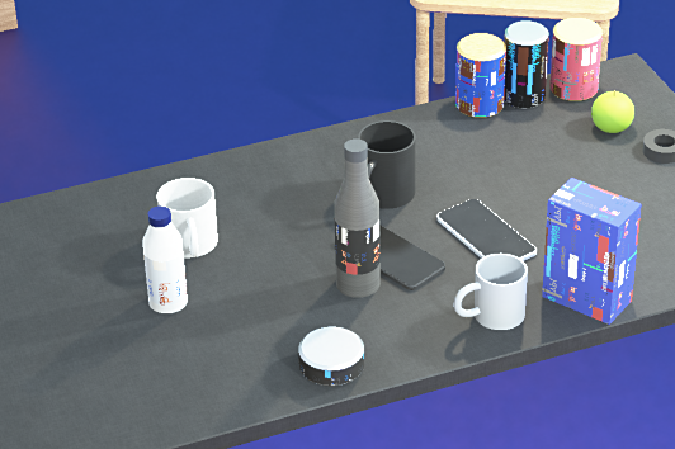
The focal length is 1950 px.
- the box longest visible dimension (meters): 0.18
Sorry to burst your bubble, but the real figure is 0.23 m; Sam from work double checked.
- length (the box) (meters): 0.23
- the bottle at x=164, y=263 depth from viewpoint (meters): 3.37
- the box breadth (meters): 0.15
